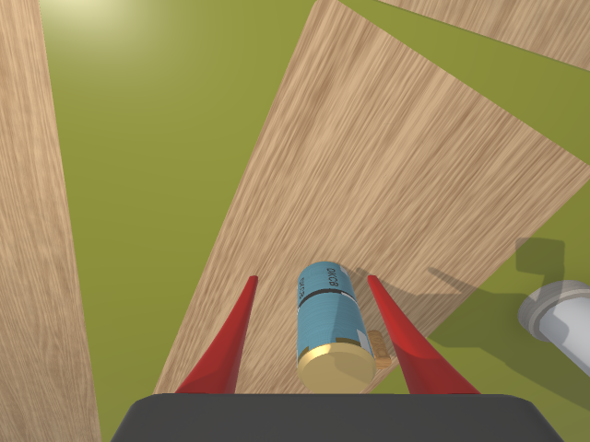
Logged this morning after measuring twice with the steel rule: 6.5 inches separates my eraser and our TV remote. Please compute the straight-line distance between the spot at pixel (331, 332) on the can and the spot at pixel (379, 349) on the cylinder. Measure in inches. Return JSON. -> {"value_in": 6.4}
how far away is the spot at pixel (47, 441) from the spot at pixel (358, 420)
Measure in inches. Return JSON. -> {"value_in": 110.9}
